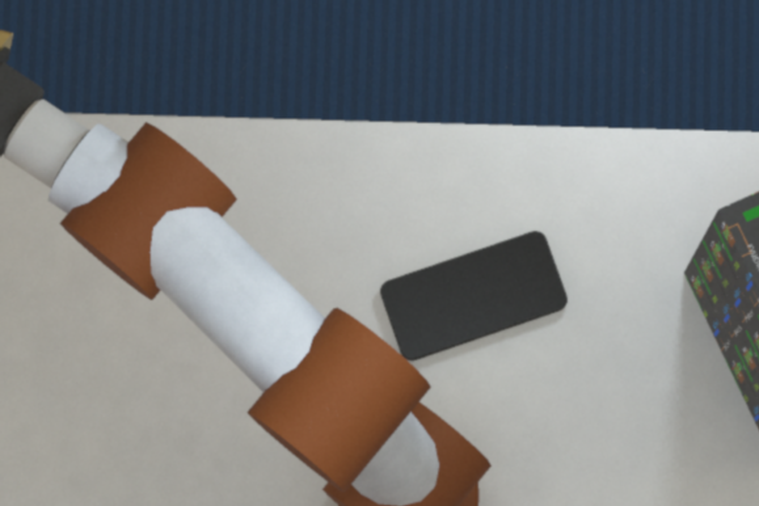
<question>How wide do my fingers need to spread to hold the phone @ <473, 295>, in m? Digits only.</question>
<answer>0.07</answer>
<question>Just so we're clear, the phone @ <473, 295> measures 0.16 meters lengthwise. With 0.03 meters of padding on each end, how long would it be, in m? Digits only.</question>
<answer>0.22</answer>
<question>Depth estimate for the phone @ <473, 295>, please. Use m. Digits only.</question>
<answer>2.5</answer>
